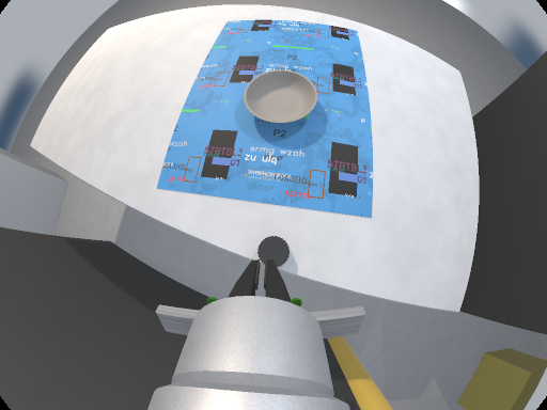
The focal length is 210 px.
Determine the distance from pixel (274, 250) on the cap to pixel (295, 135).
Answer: About 14.6 centimetres
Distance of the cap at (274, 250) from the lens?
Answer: About 21.5 centimetres
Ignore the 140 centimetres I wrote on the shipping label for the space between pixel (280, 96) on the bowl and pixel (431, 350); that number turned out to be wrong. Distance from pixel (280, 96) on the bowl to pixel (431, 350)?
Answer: About 132.1 centimetres
